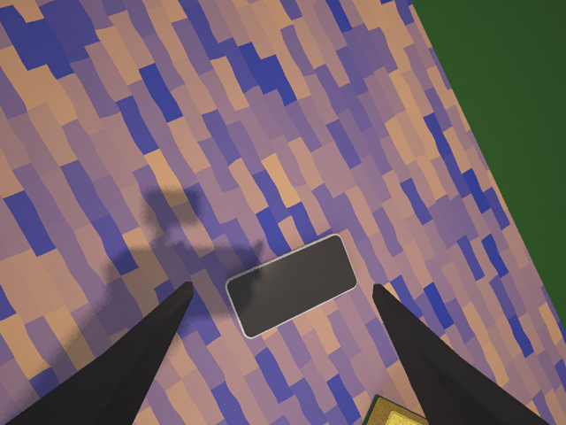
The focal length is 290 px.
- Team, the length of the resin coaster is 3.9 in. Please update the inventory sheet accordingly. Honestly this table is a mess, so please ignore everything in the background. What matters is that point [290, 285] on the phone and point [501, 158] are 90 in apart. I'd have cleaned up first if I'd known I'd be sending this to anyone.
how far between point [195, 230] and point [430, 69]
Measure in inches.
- approx. 21.1 in
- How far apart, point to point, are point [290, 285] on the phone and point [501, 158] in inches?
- 90 in
